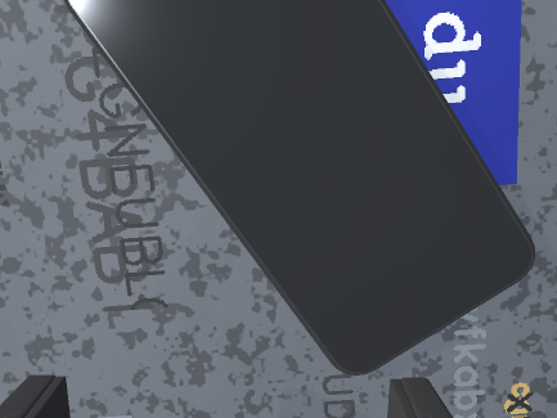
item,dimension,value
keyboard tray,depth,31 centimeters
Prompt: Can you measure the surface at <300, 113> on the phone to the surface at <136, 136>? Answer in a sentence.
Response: The 3D distance between the surface at <300, 113> on the phone and the surface at <136, 136> comes to 4.7 centimeters.

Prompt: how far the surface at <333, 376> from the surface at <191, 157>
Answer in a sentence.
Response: The straight-line distance between the surface at <333, 376> and the surface at <191, 157> is 8.2 centimeters.

